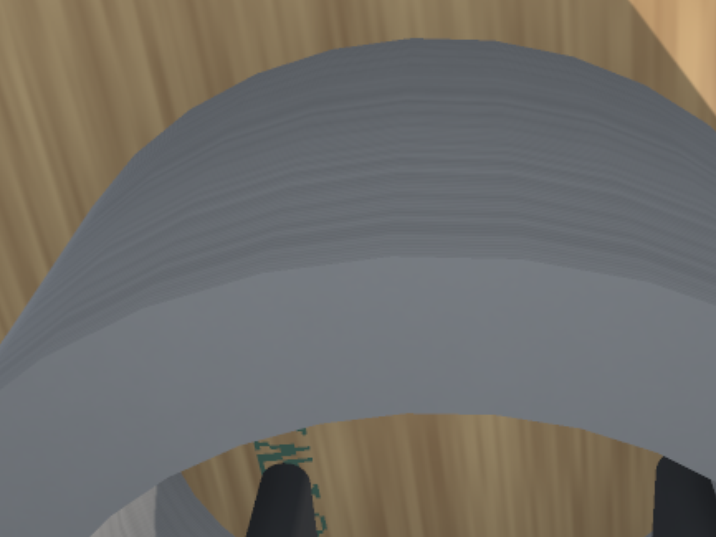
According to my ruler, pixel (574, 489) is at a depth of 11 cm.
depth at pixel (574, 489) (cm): 11
